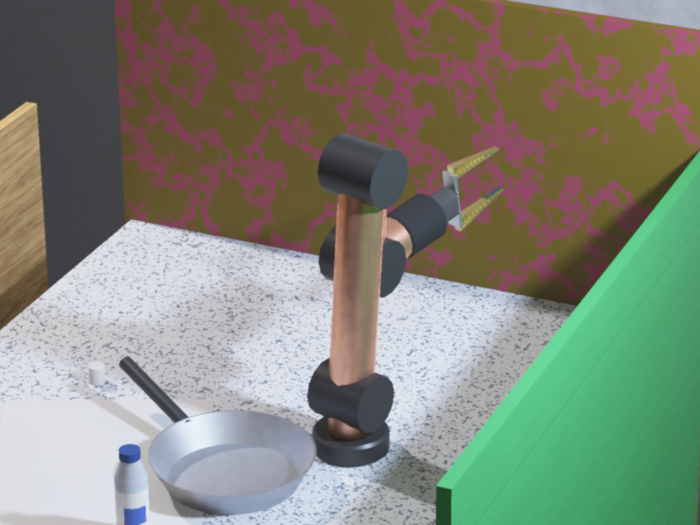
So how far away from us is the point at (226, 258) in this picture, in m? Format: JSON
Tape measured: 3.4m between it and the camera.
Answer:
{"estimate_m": 3.4}
